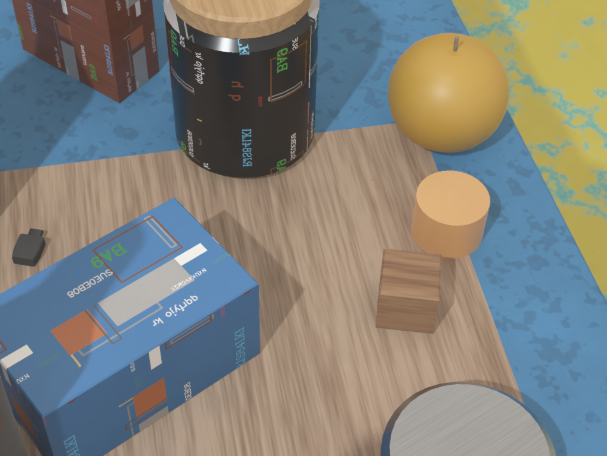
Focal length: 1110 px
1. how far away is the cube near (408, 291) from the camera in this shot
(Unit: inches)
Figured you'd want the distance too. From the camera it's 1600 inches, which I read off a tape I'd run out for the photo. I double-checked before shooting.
That 1600 inches doesn't fit this picture. I'd estimate 23.5 inches.
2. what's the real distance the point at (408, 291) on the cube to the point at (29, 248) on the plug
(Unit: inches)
8.7 inches
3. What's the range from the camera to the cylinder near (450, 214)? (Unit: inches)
25.1 inches
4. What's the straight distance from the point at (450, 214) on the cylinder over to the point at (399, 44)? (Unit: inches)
7.4 inches
